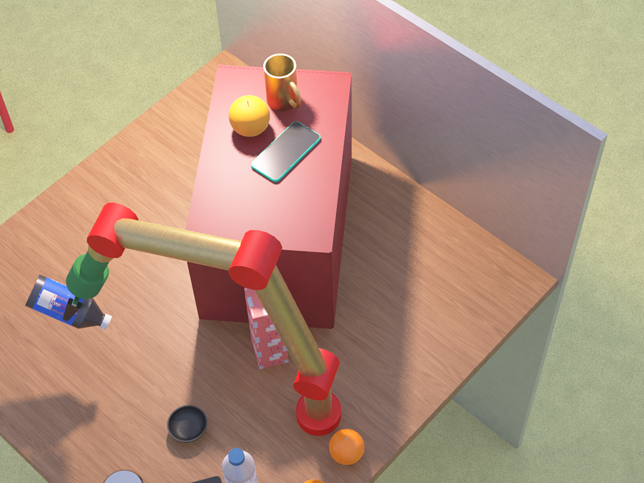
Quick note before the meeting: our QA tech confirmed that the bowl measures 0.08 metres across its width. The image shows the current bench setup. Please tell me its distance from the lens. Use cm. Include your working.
Physical span ≈ 8.0 cm (given)
Endpoints: (167, 423), (206, 423)
Span in pixels = 206 - 167 = 39 px
Focal length ≈ 1190 px
Depth = focal length * physical span / span in pixels = 1190 * 8.0 / 39 = 244.1 cm
